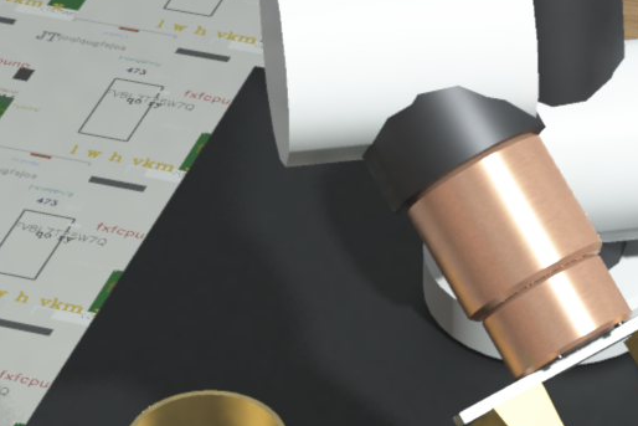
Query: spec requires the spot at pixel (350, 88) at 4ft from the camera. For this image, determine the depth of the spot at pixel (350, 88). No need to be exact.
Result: Roughly 5ft
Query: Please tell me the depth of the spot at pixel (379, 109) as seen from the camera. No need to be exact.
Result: Roughly 5ft
